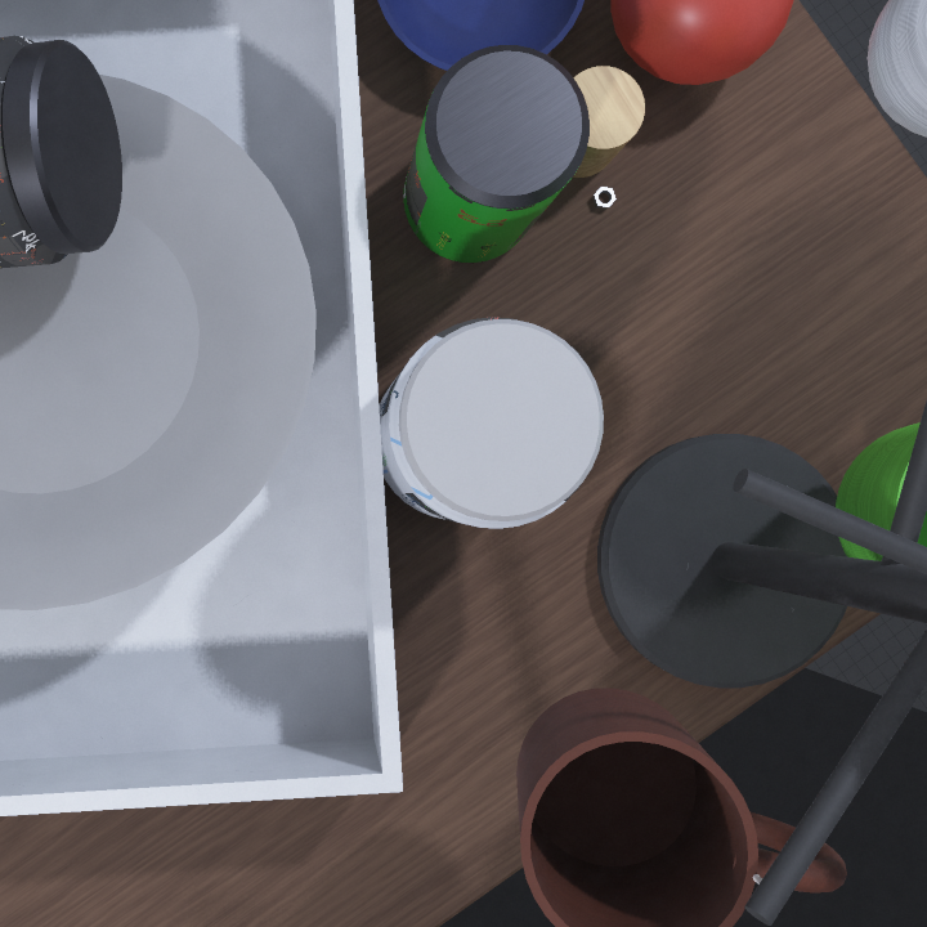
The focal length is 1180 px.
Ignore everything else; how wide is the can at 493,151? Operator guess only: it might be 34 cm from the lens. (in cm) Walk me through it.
Depth ~ 46.9 cm
Edge pixels: (429, 102), (550, 202)
Apparent size = sqrt((550 - 429)**2 + (202 - 102)**2) = 157 px
Real size = depth * apparent size / focal length = 46.9 * 157 / 1180 = 6.2 cm
